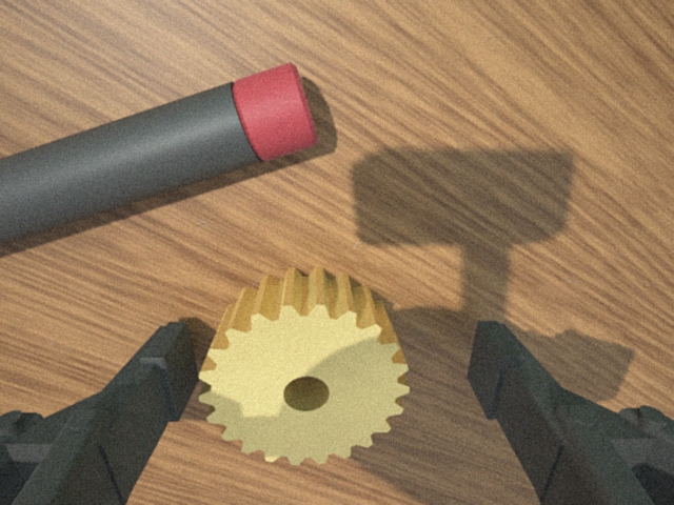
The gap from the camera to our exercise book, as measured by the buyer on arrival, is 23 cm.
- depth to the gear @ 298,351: 9 cm.
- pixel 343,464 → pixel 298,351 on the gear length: 8.1 cm.
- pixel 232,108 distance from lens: 7.1 cm.
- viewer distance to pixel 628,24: 8.5 cm.
